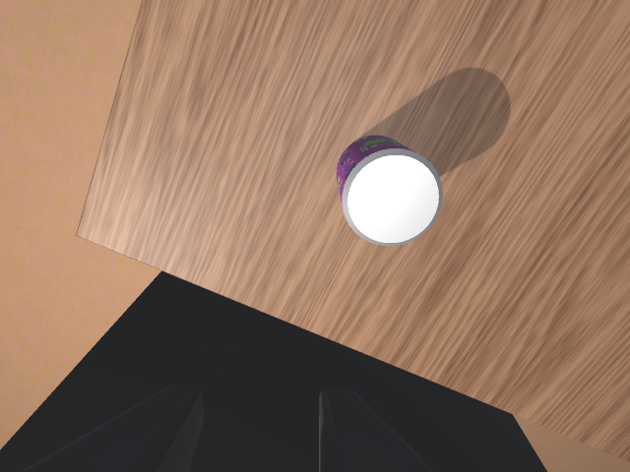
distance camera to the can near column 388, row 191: 28.3 centimetres
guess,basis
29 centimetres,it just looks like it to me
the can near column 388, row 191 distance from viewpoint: 28.3 centimetres
